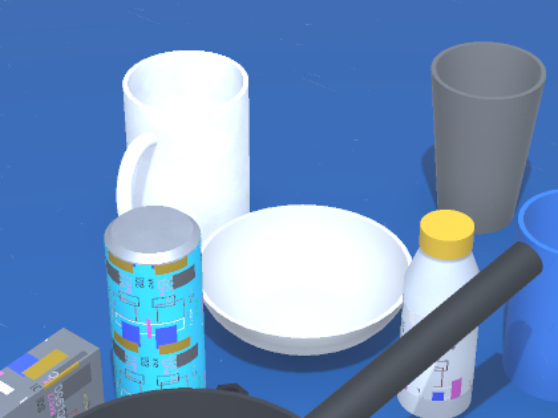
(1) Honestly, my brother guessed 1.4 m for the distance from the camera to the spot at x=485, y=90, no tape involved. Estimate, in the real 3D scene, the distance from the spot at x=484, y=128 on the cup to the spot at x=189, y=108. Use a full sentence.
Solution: The direct distance between the spot at x=484, y=128 on the cup and the spot at x=189, y=108 works out to 0.202 m.
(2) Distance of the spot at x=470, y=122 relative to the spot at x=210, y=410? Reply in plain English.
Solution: Straight-line distance, the spot at x=210, y=410 to the spot at x=470, y=122: 0.308 m.
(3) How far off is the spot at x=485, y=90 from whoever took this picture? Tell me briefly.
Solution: The depth of the spot at x=485, y=90 is 1.111 m.
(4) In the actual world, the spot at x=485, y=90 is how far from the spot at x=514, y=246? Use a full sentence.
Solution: A string stretched from the spot at x=485, y=90 to the spot at x=514, y=246 would measure 0.242 m.
